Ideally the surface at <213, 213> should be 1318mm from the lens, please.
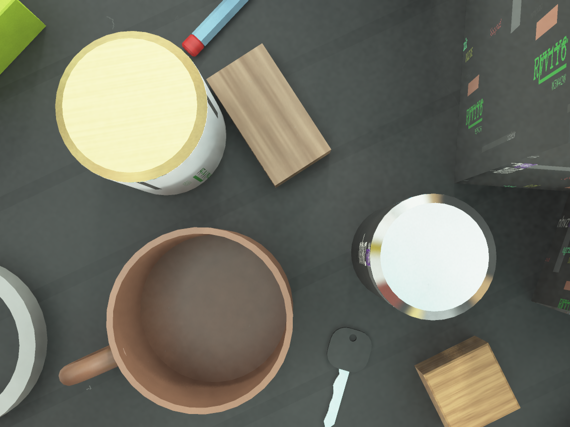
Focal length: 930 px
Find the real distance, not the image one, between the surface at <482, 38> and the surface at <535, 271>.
approximately 137mm
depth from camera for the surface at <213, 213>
approximately 522mm
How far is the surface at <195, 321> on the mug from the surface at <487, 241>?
approximately 192mm
